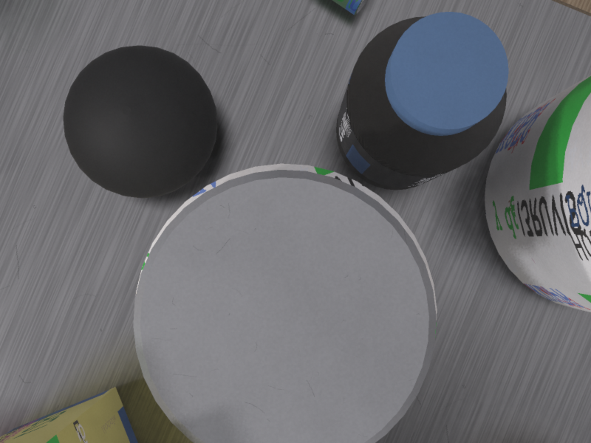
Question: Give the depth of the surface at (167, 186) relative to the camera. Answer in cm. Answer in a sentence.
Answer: The surface at (167, 186) sits about 29.6 cm away.

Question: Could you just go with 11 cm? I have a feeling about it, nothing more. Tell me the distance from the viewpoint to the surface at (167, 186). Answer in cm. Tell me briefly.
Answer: About 29.6 cm.

